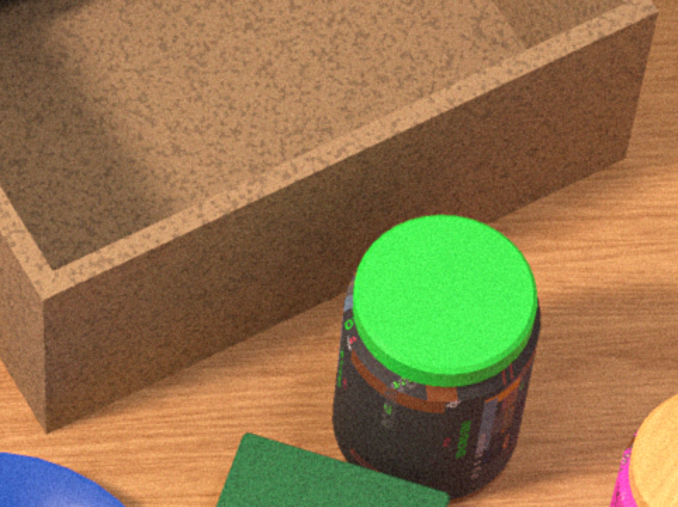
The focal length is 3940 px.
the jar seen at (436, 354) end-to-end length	12 cm
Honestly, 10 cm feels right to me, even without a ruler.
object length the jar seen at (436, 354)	12 cm
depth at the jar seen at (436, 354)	162 cm
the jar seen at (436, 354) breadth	8 cm
